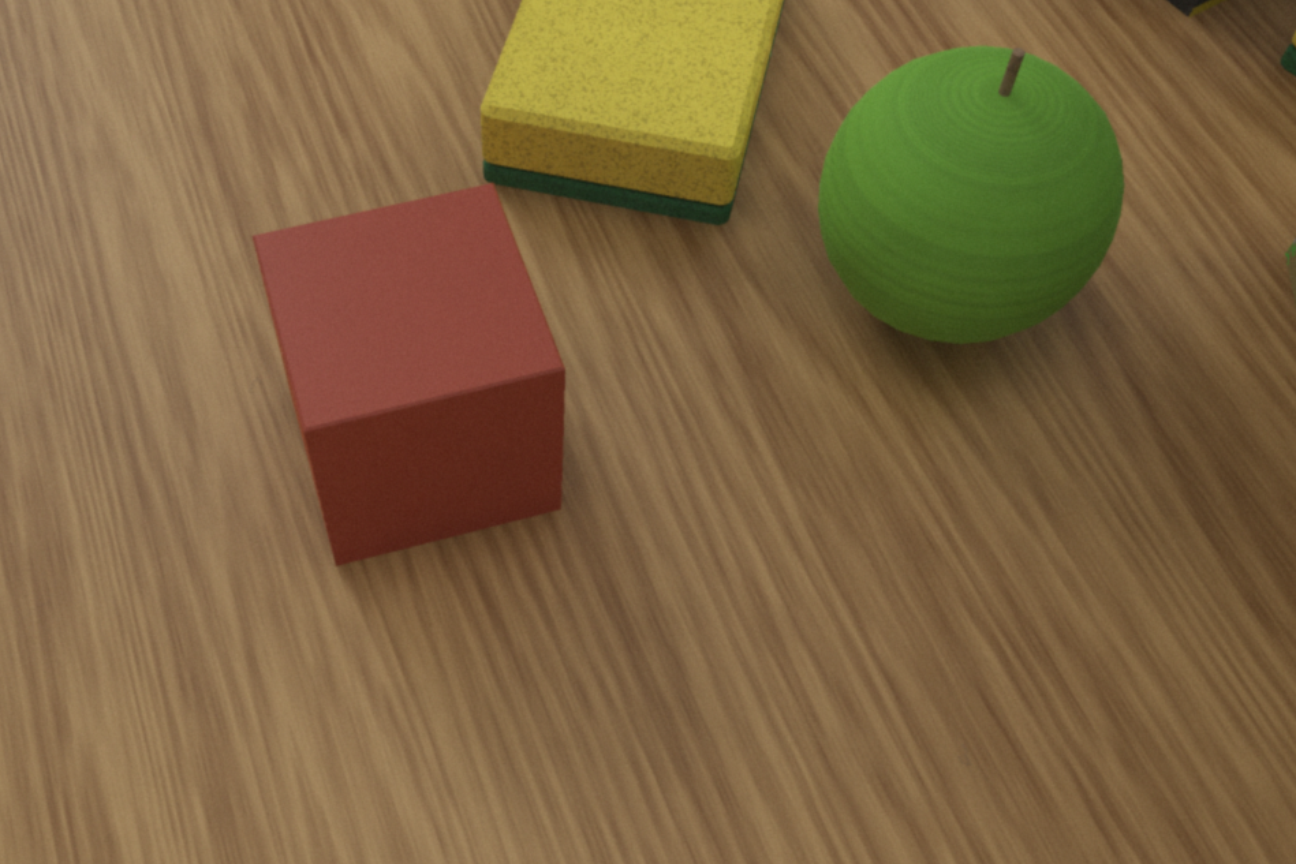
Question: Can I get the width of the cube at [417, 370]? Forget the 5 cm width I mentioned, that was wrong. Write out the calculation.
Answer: Depth ~ 26.8 cm
Edges: (292, 401), (552, 335)
Size in pixels = sqrt((552 - 292)**2 + (401 - 335)**2) = 268 px
Focal length ~ 1430 px
Physical size = depth * size in pixels / focal length = 26.8 * 268 / 1430 = 5.0 cm
